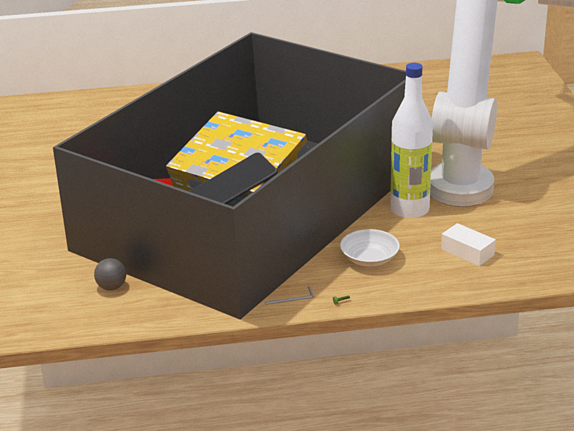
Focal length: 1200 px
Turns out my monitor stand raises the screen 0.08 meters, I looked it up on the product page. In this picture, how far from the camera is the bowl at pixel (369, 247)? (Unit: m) approx. 2.21 meters
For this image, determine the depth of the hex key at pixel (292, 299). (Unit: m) approx. 2.08 meters
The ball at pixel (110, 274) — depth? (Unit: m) approx. 2.09 meters
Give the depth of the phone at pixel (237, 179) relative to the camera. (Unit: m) approx. 2.09 meters
